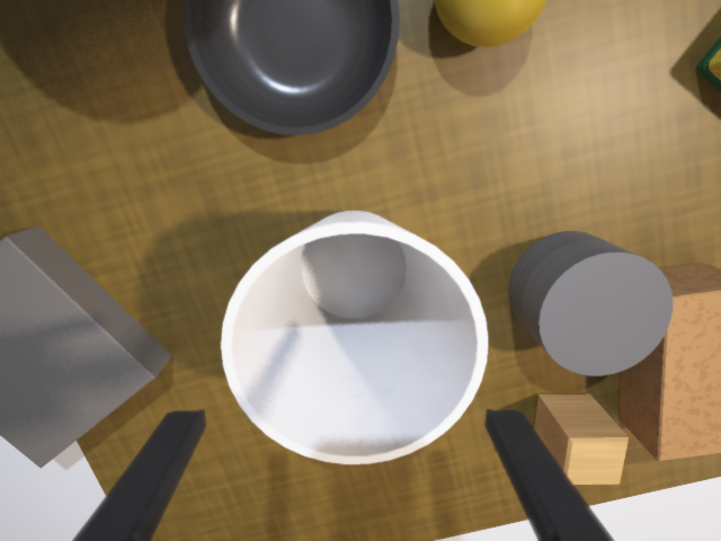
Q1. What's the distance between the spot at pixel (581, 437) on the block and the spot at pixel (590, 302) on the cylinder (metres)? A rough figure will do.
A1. roughly 0.07 meters

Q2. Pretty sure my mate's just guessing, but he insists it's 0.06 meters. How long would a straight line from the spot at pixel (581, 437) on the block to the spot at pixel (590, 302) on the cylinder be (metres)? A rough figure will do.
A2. roughly 0.07 meters

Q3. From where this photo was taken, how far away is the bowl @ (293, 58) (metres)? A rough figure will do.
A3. roughly 0.2 meters

